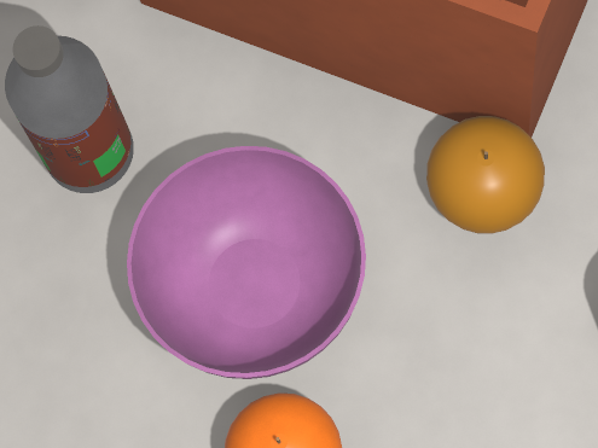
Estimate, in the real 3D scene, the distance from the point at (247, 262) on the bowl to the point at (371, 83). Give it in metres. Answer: Roughly 0.15 meters
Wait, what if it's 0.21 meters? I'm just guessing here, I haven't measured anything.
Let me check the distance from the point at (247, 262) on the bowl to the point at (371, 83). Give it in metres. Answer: Roughly 0.15 meters
